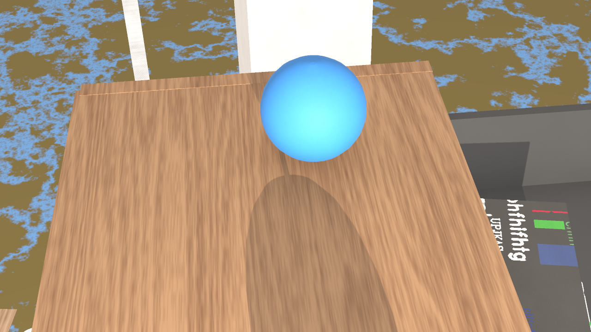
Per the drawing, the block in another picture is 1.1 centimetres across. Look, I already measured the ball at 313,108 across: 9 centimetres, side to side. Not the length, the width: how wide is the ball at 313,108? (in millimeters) 90
